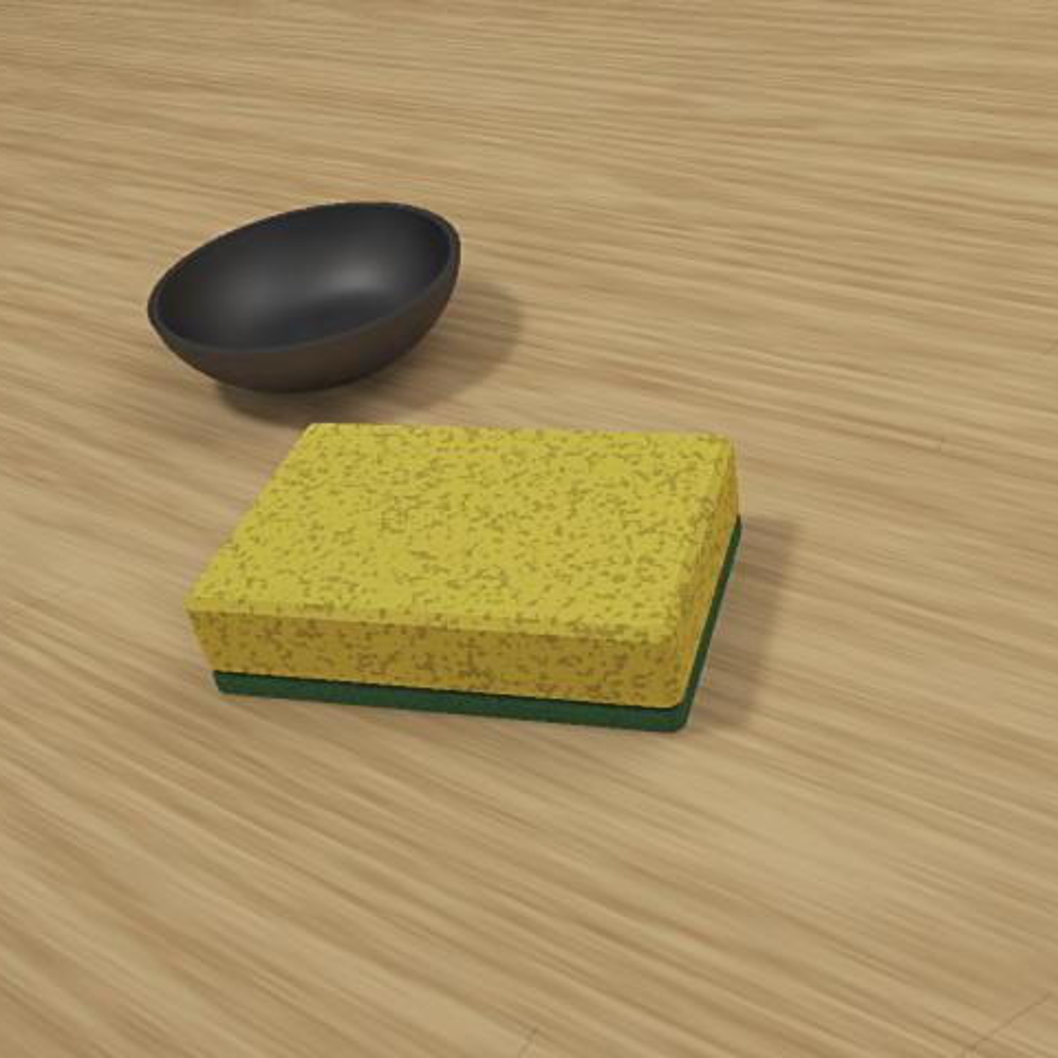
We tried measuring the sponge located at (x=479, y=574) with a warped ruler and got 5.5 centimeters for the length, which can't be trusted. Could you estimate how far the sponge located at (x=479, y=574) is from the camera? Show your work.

Actual size ≈ 10.7 cm
Edges: (226, 543), (723, 586)
Apparent size = √((723 - 226)² + (586 - 543)²) = 499 px
Focal length ≈ 1470 px
Distance = focal length × actual size / apparent size = 1470 × 10.7 / 499 = 31.5 cm
